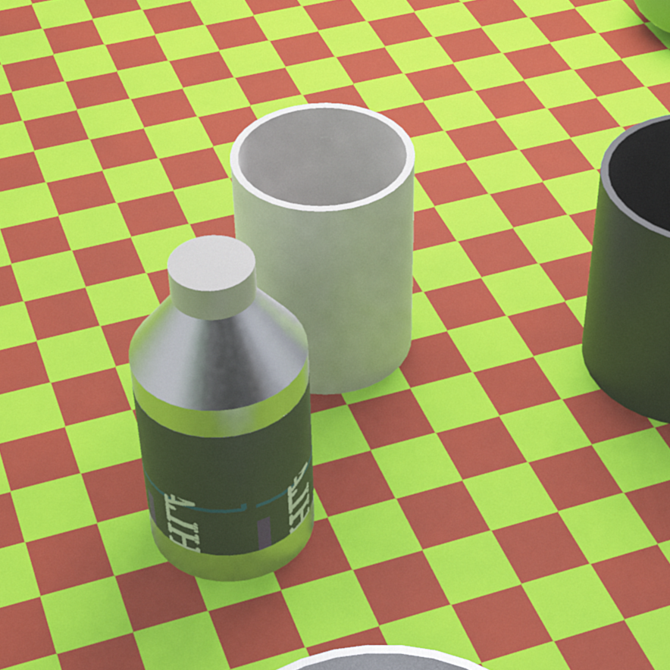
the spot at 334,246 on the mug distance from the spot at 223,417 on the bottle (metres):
0.109
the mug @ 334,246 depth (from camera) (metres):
0.661
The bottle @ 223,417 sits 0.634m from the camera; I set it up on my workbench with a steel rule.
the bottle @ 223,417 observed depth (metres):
0.634
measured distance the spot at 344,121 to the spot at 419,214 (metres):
0.122
